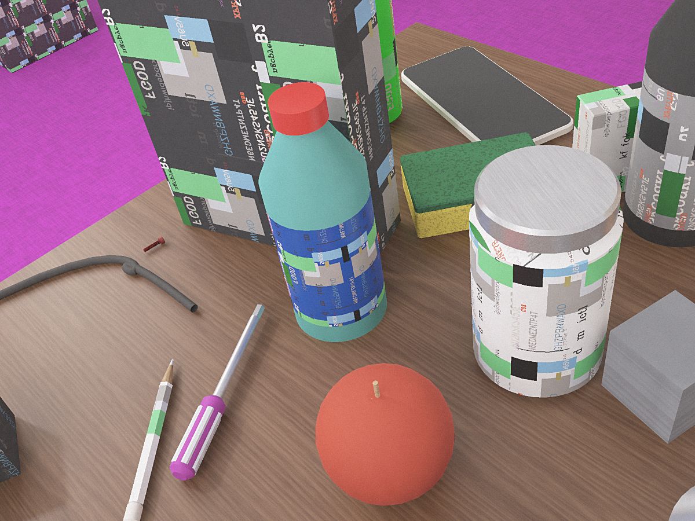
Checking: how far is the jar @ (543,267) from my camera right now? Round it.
About 35 centimetres.
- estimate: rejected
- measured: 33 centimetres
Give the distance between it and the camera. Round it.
33 centimetres from the camera.
